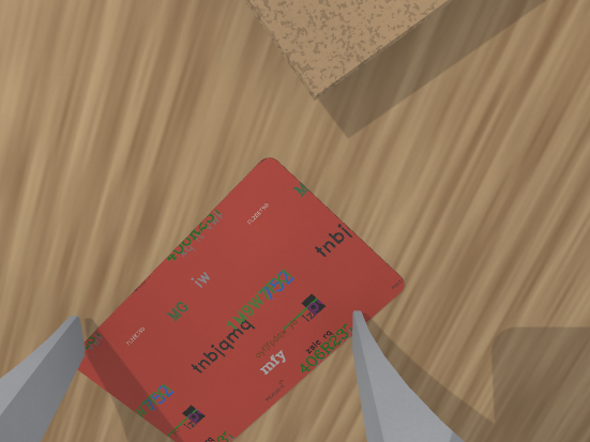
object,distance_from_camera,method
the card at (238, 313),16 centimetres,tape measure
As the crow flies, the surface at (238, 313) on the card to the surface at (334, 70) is 7.3 centimetres.
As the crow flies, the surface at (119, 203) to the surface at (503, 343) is 11.3 centimetres.
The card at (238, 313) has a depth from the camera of 16 centimetres.
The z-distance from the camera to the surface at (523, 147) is 14.6 centimetres.
